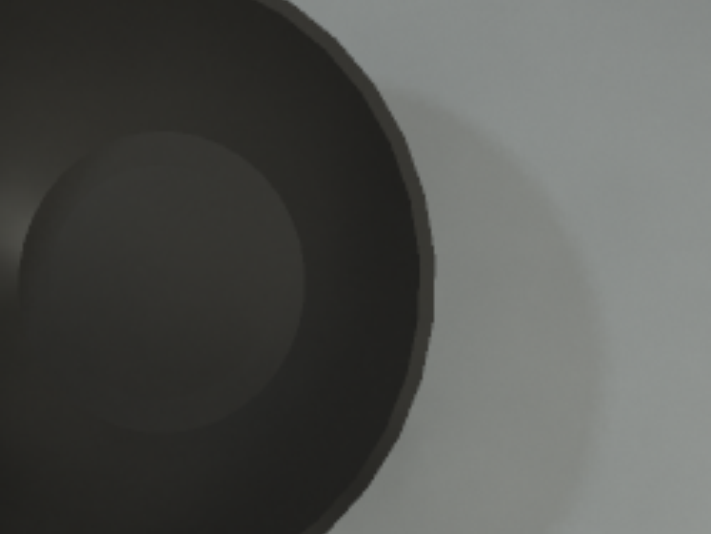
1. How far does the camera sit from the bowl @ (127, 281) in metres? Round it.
Estimated at 0.23 metres.
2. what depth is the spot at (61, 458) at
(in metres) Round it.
That's 0.22 metres.
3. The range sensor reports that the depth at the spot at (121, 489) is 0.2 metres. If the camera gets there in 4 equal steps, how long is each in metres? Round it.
Going by the figure you gave, it's 0.05 metres.
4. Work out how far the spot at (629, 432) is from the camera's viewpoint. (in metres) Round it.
0.2 metres from the camera.
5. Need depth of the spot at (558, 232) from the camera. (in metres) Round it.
The depth is 0.2 metres.
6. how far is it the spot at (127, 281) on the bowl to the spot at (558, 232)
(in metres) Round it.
Straight line: 0.1 metres.
